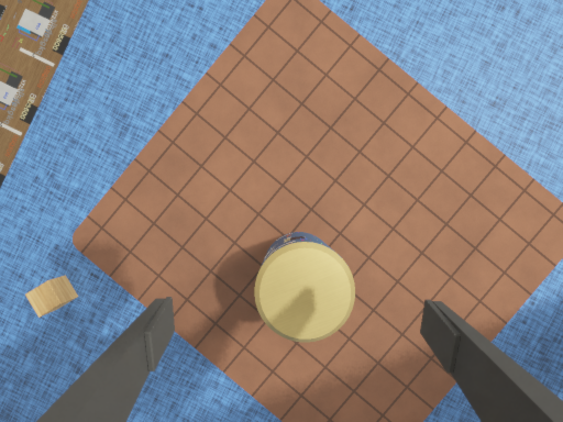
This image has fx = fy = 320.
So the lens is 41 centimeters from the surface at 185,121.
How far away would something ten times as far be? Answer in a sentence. It works out to 410 centimeters.
